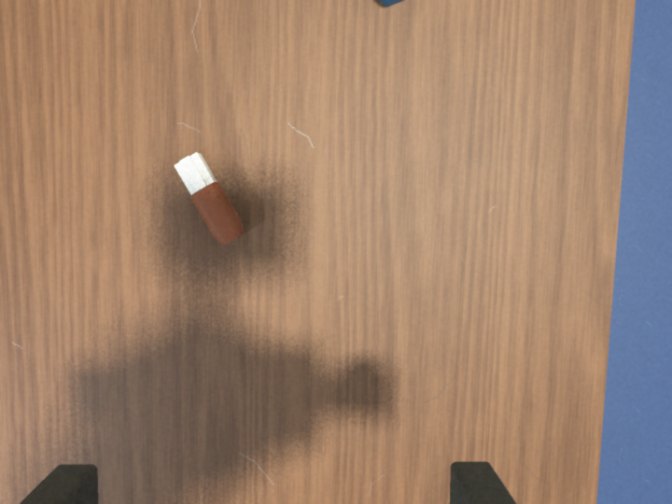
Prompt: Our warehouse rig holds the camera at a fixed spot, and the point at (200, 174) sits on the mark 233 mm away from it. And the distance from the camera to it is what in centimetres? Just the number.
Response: 23.3

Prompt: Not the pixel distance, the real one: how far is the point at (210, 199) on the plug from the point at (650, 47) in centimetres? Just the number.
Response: 79.4

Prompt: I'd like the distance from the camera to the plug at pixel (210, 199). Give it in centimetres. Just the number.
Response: 23.3

